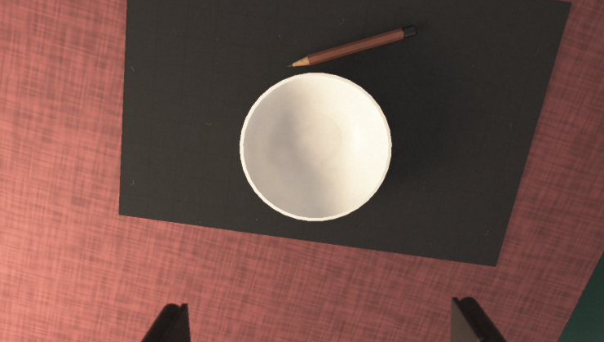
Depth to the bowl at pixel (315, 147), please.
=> 48.1 centimetres
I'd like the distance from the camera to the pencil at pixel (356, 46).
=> 44.8 centimetres
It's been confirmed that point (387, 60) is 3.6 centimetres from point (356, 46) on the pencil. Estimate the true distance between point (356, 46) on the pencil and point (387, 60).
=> 3.6 centimetres
